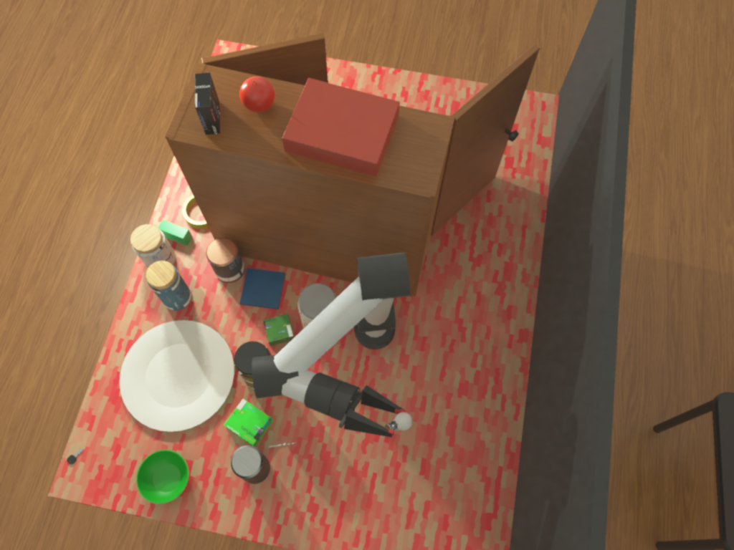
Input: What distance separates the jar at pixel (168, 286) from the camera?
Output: 1.473 m
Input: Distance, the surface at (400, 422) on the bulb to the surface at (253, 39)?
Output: 2.328 m
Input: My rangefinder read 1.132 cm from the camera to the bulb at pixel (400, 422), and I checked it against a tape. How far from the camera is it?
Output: It looks closer to 1.132 m, so I'd double-check that 1.132 cm.
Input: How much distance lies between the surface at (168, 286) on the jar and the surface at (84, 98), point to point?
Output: 1.756 m
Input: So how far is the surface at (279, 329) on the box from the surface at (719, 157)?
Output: 2.129 m
